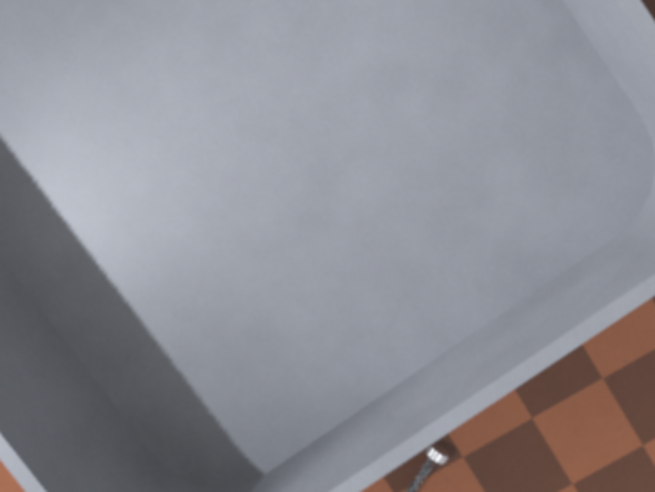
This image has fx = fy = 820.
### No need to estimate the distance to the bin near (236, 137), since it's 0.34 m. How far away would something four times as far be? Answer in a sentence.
That comes to 1.36 m.

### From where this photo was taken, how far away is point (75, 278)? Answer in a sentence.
That's 0.359 m.

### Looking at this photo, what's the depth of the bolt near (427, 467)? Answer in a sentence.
It's 0.349 m away.

